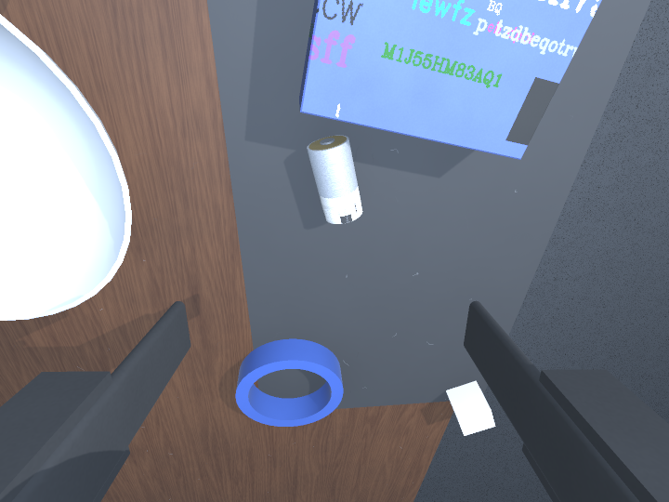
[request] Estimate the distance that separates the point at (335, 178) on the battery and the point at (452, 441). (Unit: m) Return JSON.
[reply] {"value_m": 2.501}
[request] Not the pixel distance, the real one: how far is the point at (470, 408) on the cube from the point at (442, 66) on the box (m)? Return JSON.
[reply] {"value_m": 0.324}
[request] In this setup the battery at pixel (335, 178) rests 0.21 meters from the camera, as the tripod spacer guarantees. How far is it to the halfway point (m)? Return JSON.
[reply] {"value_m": 0.105}
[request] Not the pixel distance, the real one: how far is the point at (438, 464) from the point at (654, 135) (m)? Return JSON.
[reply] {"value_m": 2.228}
